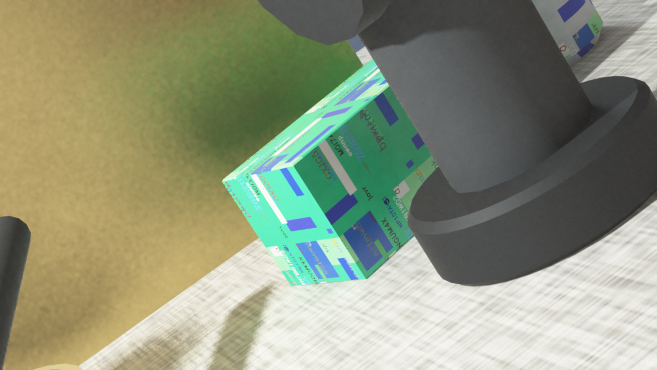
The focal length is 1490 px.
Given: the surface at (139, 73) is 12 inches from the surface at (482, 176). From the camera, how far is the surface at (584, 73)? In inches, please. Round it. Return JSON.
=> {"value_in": 32}
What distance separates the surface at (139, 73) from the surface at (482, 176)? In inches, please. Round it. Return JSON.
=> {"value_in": 12}
